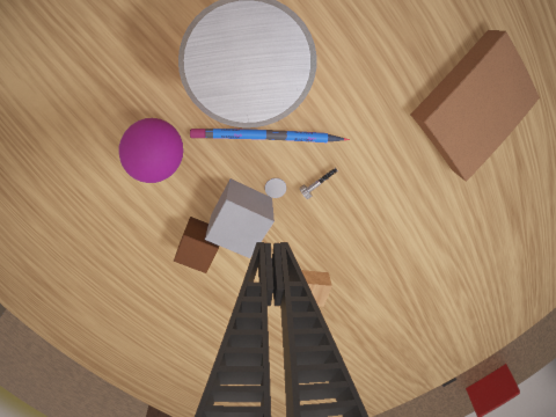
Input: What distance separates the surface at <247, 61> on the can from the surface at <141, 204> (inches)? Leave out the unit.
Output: 8.4
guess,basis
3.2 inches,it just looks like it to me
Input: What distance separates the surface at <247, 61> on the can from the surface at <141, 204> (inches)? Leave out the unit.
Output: 8.4
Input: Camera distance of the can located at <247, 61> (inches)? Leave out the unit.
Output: 5.8
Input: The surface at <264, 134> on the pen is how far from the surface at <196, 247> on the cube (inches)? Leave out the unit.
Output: 4.9
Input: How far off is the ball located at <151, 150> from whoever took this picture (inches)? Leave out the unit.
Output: 8.8
